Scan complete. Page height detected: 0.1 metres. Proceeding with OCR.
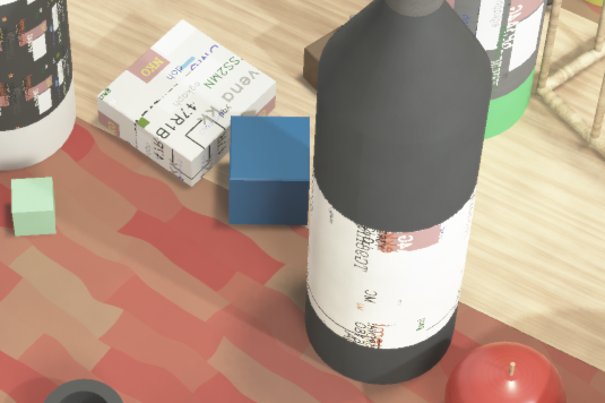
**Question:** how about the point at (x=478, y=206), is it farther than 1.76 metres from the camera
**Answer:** no

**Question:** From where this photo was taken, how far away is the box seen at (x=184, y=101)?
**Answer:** about 1.4 metres

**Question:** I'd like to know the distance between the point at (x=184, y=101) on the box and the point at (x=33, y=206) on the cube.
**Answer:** about 0.12 metres

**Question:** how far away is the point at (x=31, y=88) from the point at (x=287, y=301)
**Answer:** about 0.2 metres

